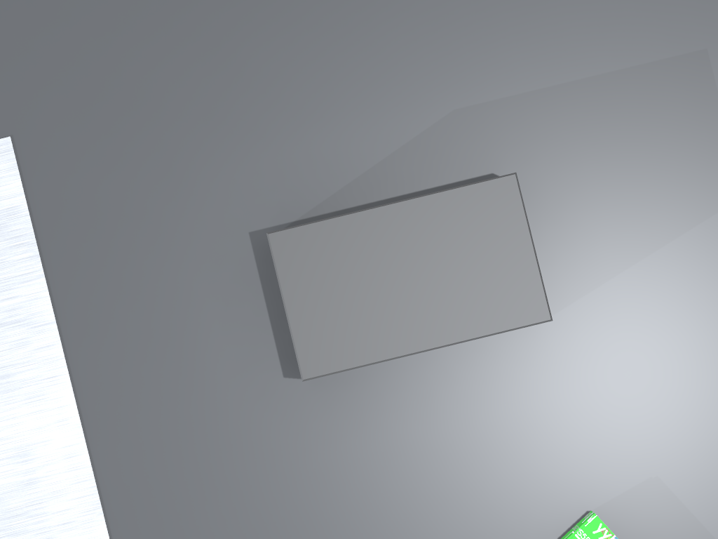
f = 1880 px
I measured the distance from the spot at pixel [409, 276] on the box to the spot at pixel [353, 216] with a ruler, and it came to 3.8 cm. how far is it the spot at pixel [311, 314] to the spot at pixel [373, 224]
As the crow flies, the spot at pixel [311, 314] to the spot at pixel [373, 224] is 5 cm.

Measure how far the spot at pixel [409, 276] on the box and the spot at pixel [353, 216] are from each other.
The direct distance between the spot at pixel [409, 276] on the box and the spot at pixel [353, 216] works out to 3.8 cm.

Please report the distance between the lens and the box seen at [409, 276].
The distance between the lens and the box seen at [409, 276] is 86.7 cm.

